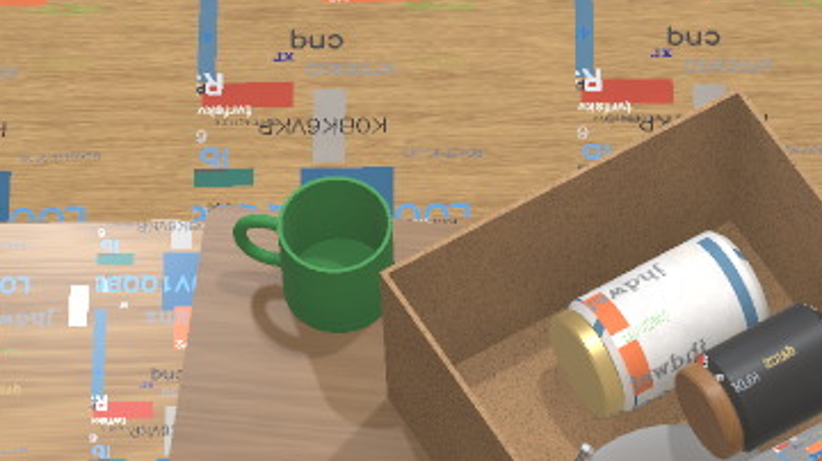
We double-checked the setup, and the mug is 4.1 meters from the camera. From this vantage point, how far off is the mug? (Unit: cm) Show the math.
Depth ≈ 410.0 cm (as stated)
No estimate is needed, so the answer is 410.0 cm.
